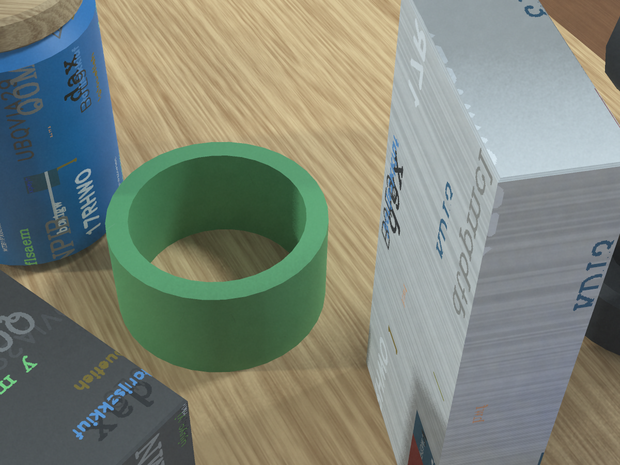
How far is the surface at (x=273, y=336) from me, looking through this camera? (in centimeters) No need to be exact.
approx. 43 centimetres
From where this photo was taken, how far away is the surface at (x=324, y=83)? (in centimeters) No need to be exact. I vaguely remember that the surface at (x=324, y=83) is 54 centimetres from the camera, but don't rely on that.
approx. 57 centimetres
